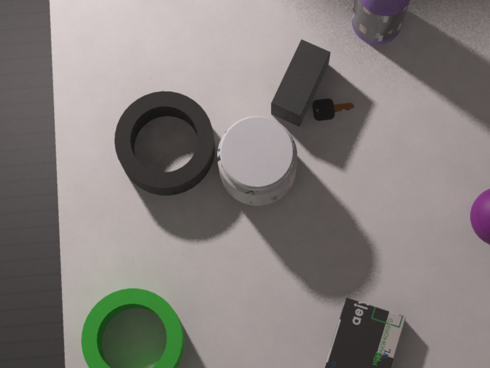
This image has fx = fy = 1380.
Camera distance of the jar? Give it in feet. roughly 4.9 feet
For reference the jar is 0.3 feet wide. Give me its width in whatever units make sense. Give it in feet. 0.3 feet
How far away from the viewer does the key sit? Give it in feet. roughly 5.6 feet
